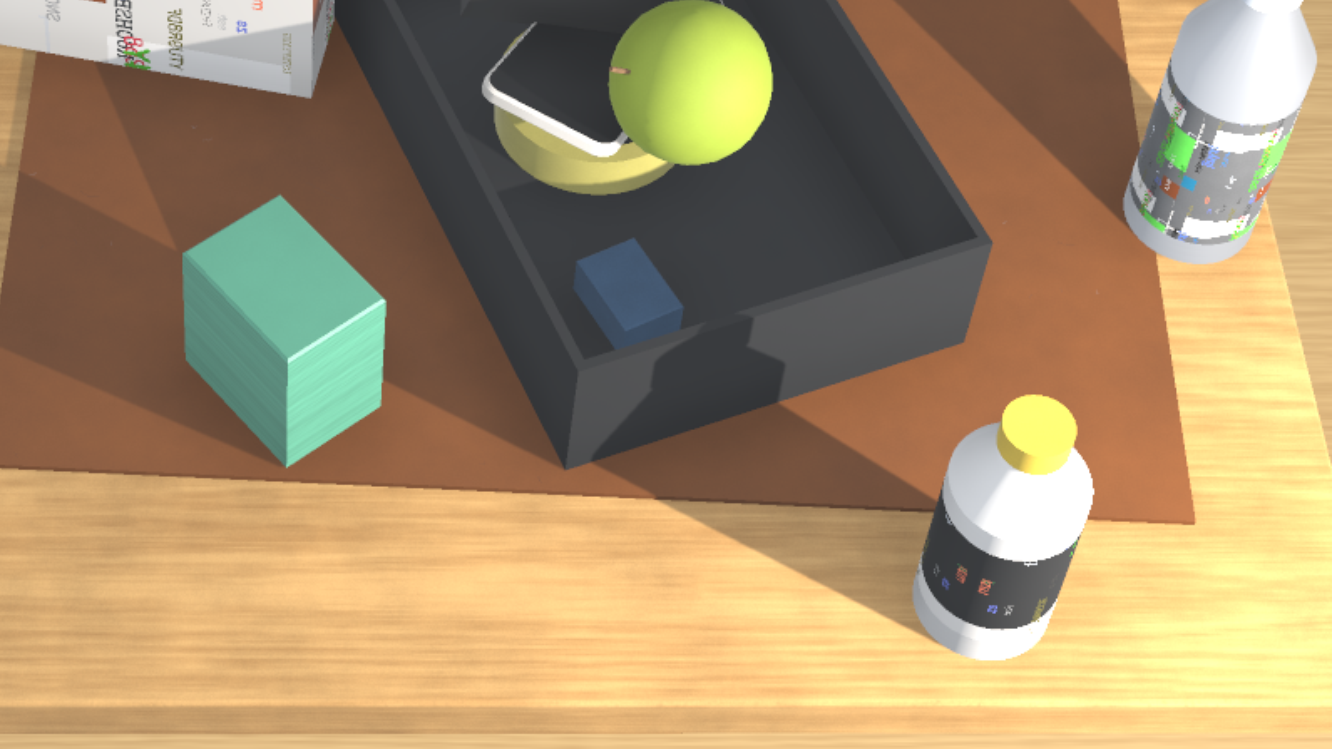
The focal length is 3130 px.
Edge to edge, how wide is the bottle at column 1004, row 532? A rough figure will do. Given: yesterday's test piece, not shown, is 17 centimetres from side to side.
6 centimetres
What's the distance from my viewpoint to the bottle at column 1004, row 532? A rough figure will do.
126 centimetres
